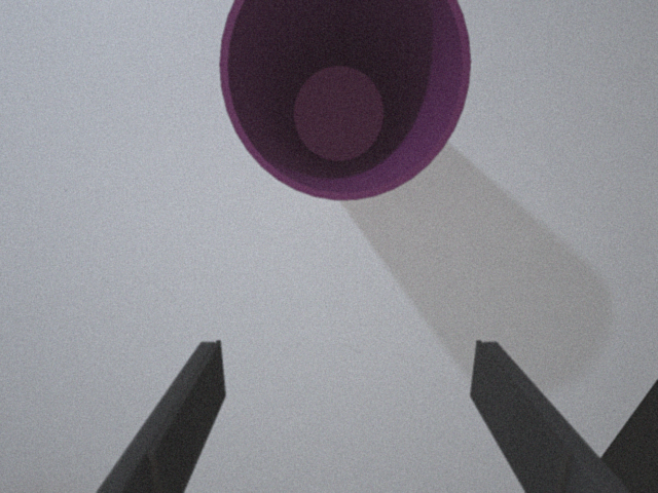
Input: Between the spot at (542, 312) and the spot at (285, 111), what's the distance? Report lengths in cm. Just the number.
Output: 22.9
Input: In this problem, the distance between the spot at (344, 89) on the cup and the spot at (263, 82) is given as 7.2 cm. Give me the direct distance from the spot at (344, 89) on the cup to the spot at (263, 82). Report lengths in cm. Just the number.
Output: 7.2
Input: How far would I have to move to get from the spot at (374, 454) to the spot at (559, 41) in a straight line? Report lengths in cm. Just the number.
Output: 32.3
